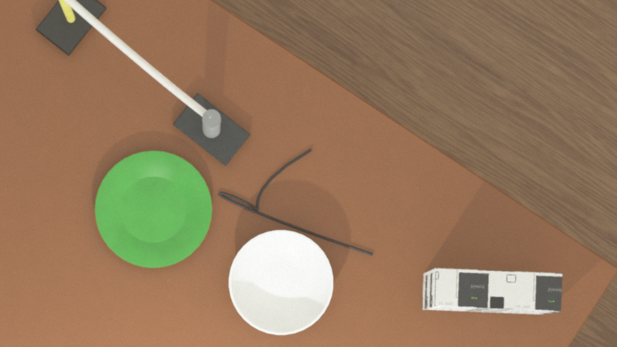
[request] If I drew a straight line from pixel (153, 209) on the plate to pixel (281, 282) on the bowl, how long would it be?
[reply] It's about 0.23 meters.
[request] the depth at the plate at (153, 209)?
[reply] I'd estimate 5.32 meters.
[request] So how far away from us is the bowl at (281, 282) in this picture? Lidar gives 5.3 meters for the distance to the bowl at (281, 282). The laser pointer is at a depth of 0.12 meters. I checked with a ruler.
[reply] No need to estimate: it's 5.3 meters.
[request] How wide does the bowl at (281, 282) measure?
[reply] 0.16 meters
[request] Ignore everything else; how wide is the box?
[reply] 0.06 meters
